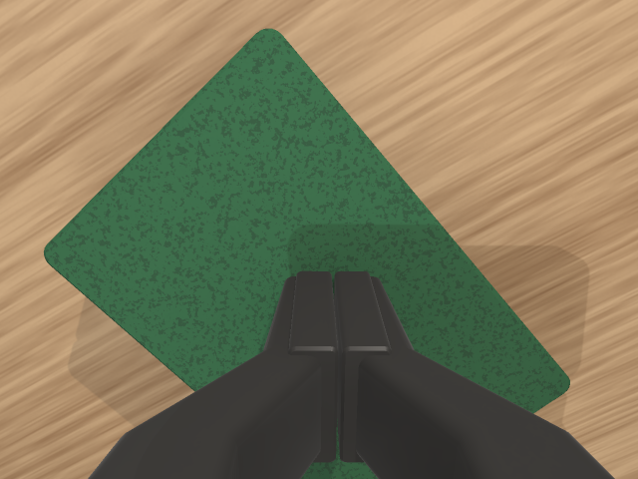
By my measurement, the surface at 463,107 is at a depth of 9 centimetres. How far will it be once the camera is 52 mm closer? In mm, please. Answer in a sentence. That comes to 38 mm.
